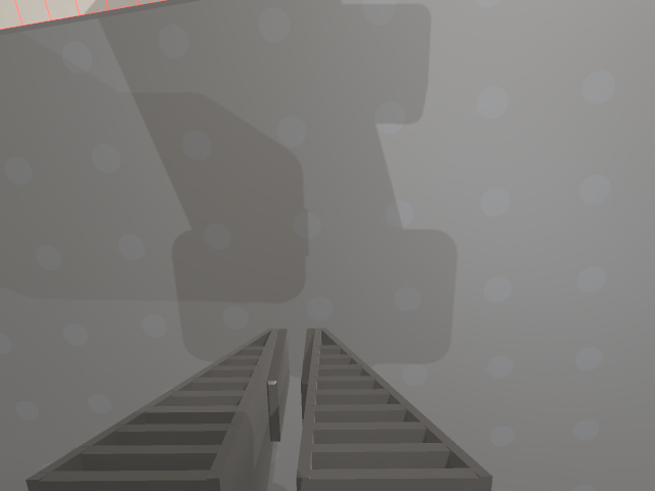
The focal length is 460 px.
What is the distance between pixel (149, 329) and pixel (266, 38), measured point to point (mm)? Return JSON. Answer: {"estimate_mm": 106}
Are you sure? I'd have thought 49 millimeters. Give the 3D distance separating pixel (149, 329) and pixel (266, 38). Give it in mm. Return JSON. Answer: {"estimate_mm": 106}
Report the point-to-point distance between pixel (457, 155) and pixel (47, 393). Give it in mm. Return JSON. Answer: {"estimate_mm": 172}
